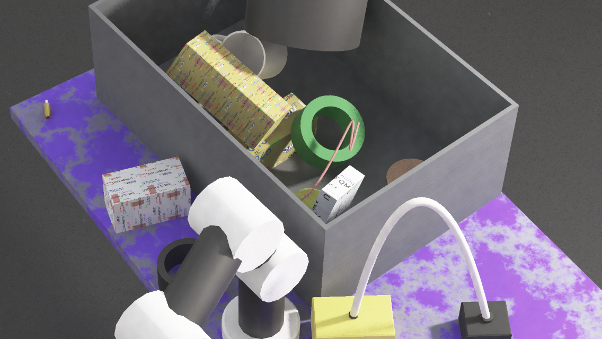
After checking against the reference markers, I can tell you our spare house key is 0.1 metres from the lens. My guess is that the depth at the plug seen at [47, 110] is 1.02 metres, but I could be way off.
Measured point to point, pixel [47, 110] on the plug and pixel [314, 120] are 0.47 metres apart.
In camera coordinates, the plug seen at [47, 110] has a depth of 2.73 metres.
